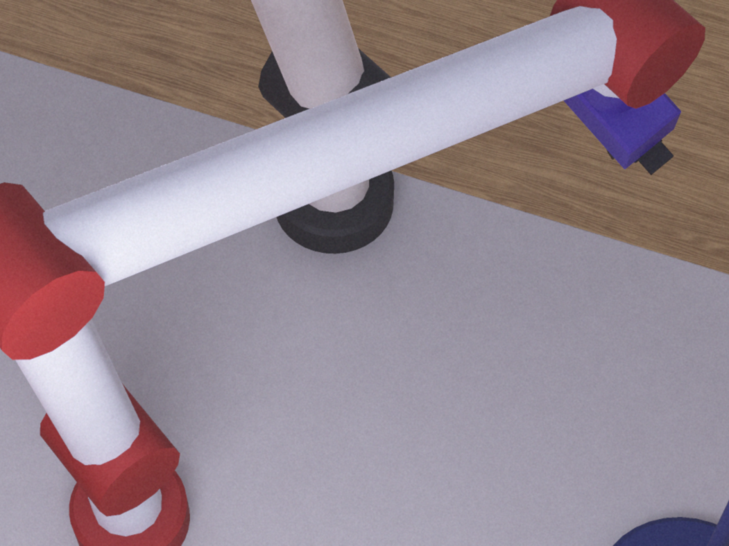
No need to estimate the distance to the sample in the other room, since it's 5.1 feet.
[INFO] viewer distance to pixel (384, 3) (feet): 8
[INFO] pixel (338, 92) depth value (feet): 4
